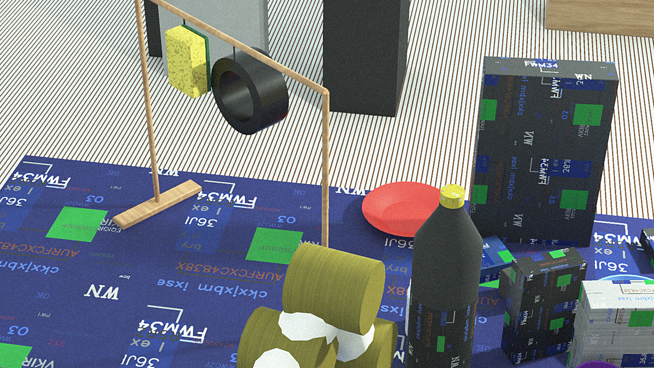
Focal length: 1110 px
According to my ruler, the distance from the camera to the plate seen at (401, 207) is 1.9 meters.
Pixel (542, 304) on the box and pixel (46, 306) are 0.74 meters apart.
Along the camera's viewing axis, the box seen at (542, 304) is 1.54 meters out.
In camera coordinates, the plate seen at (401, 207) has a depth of 1.9 meters.
